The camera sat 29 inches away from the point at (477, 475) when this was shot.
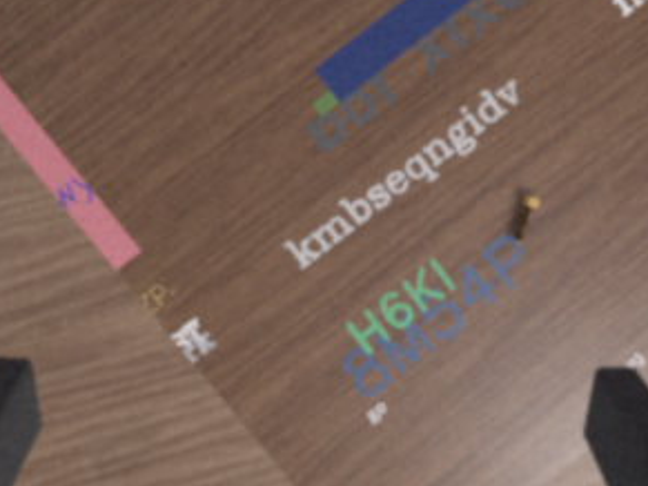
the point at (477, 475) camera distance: 29 inches.
